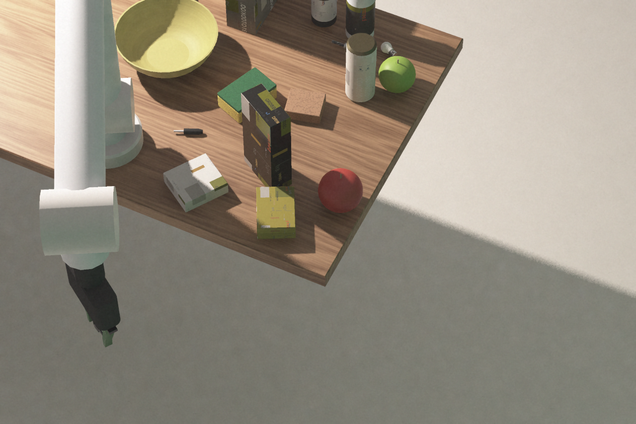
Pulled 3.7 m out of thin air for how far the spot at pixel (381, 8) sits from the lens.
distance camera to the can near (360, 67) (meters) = 3
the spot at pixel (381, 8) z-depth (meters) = 4.3
